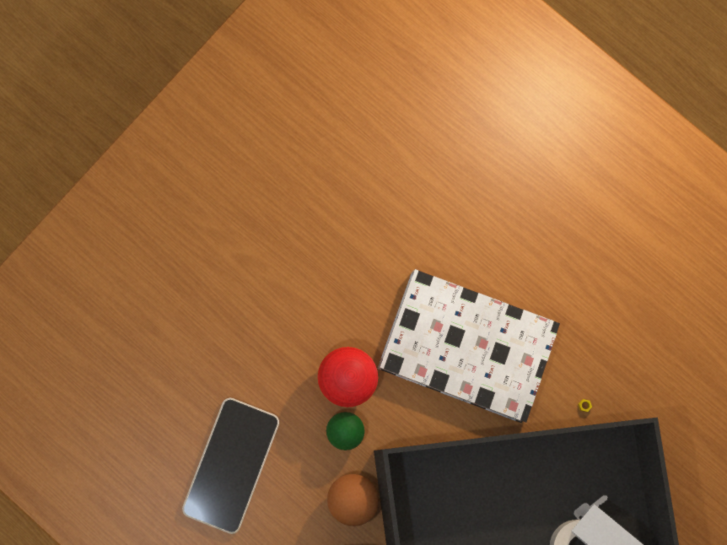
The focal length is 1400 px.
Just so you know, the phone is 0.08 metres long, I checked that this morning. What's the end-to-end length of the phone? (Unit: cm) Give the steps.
True size: about 8.0 cm (given)
So the length is 8.0 cm.
